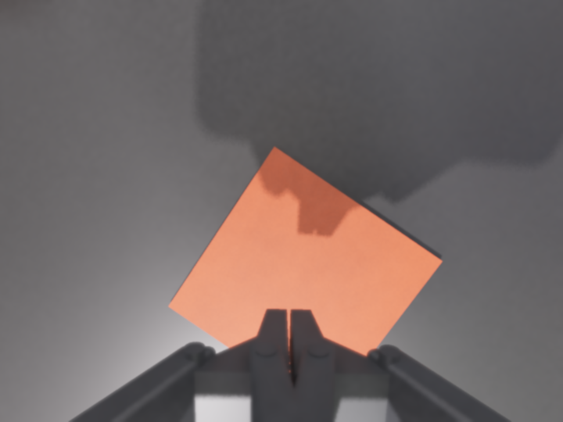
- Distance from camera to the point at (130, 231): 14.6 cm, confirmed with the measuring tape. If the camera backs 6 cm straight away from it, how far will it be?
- 20.6 cm
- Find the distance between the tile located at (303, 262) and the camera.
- 14 cm
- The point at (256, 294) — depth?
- 14.3 cm
